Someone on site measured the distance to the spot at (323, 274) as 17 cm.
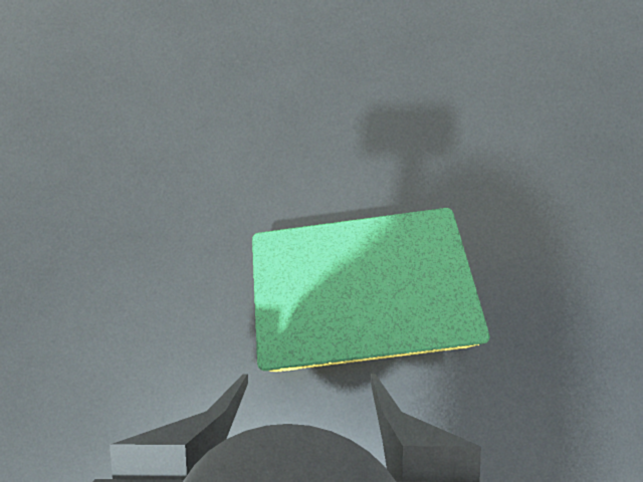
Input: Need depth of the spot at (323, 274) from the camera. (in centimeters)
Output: Using the given value, 17 cm.
